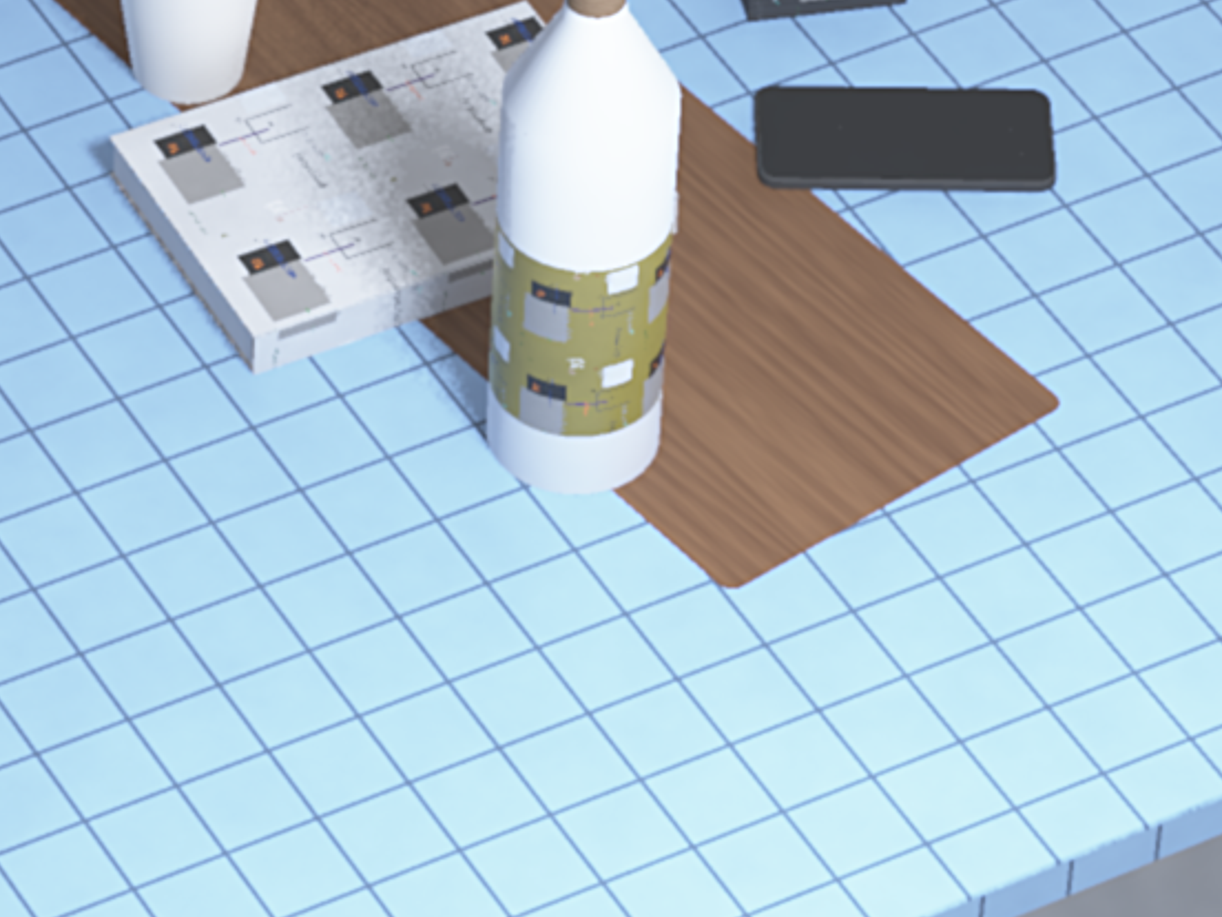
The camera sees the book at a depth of 4.6 metres.
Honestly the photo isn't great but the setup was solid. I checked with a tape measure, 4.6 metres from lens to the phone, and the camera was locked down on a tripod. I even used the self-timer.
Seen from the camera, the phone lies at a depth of 4.6 metres.
